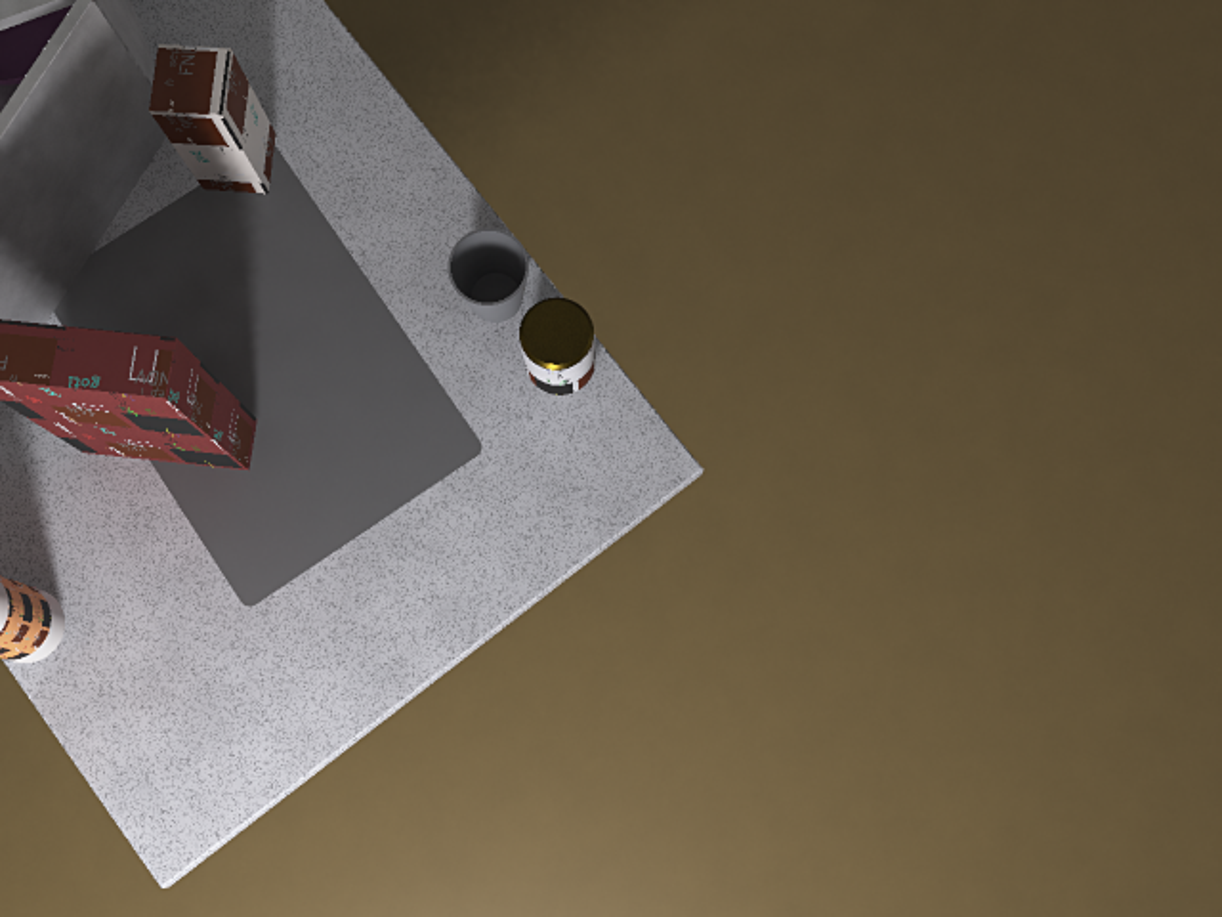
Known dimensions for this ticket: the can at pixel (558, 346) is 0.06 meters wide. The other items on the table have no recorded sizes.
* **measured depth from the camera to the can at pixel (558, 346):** 1.31 meters
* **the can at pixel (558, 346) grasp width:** 0.06 meters
